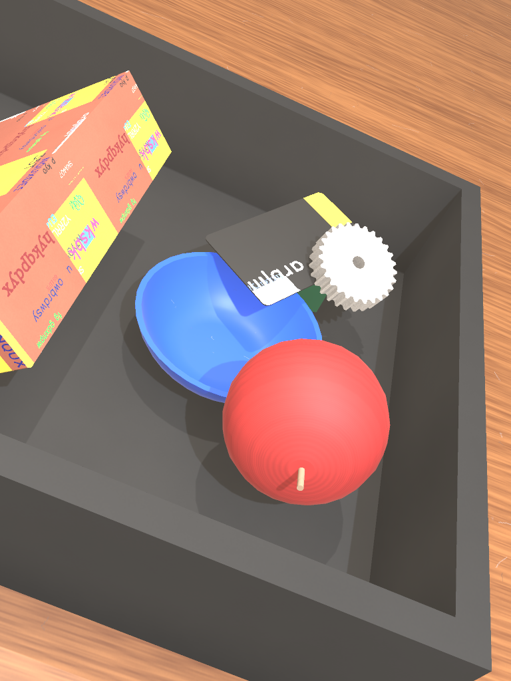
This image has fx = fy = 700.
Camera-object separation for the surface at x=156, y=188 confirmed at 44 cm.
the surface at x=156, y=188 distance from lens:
44 cm.
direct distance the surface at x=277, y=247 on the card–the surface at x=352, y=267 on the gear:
4.2 cm.
